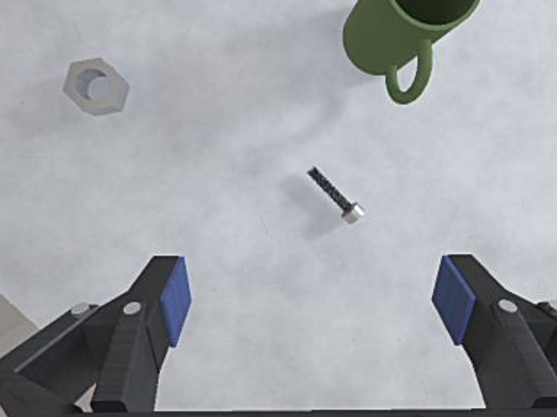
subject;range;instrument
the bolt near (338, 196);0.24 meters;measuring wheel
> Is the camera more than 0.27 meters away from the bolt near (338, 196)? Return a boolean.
false
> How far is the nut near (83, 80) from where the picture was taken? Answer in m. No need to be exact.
0.22
